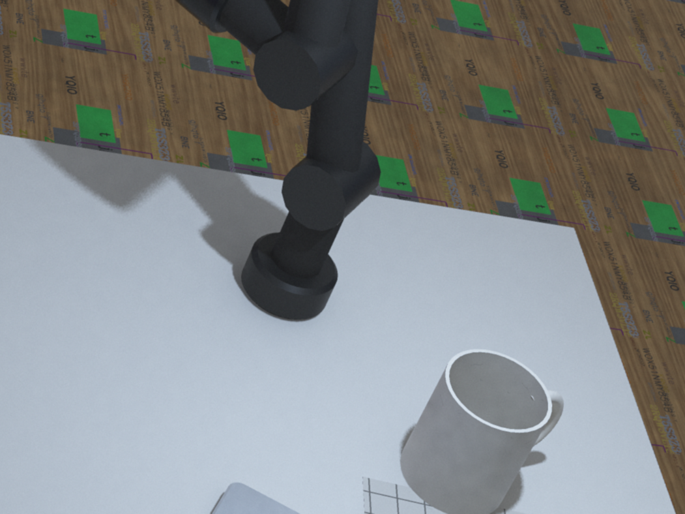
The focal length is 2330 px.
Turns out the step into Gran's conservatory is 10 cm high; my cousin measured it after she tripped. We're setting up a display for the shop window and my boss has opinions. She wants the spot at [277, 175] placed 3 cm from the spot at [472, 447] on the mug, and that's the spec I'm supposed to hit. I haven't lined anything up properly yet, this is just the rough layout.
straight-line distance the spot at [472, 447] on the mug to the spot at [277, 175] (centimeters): 162
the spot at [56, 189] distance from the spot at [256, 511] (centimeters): 36
